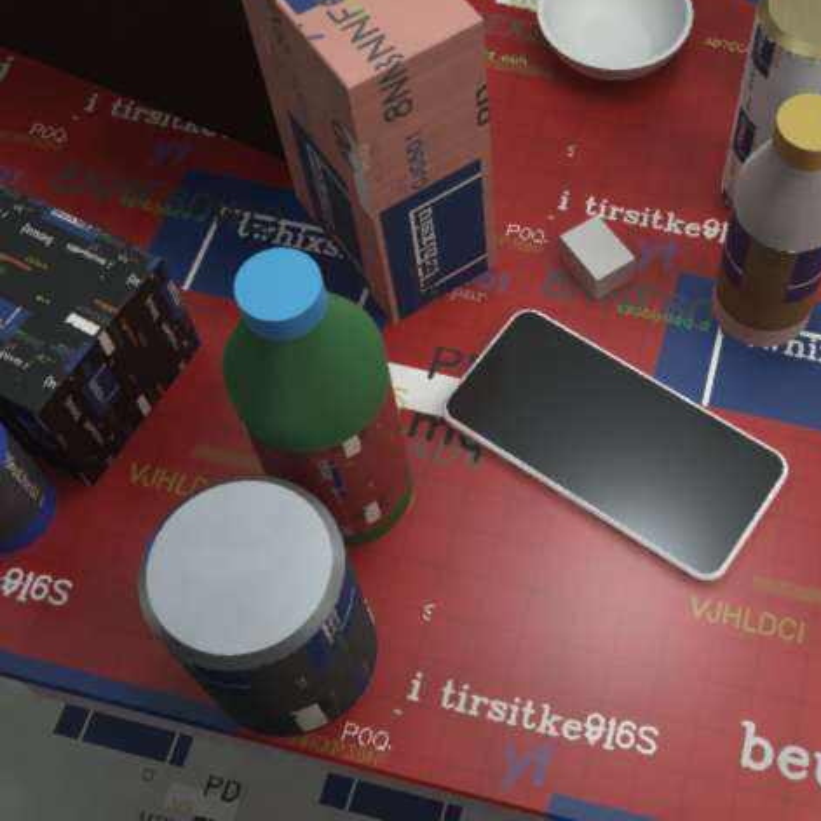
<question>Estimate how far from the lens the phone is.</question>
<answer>23 in.</answer>
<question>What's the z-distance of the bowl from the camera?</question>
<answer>28.1 in.</answer>
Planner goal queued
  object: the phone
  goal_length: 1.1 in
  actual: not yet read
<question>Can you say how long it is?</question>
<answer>6.1 in.</answer>
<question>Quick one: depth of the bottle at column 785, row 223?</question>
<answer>21 in.</answer>
